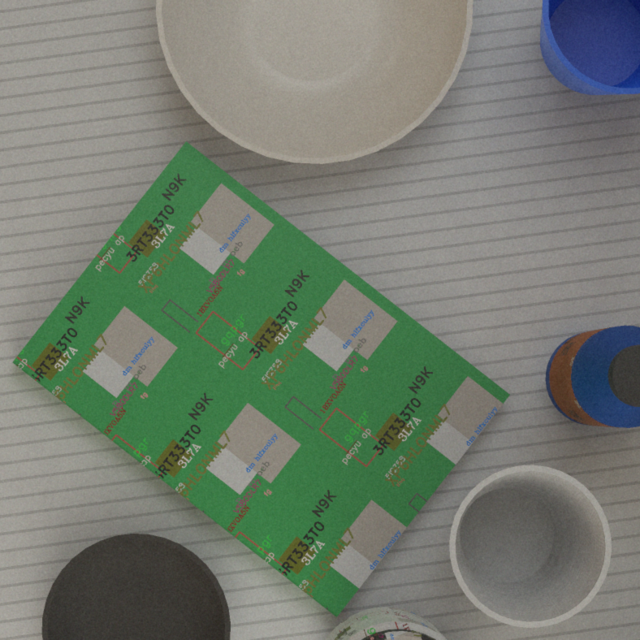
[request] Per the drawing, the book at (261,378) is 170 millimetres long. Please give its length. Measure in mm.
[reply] 170 millimetres end to end.
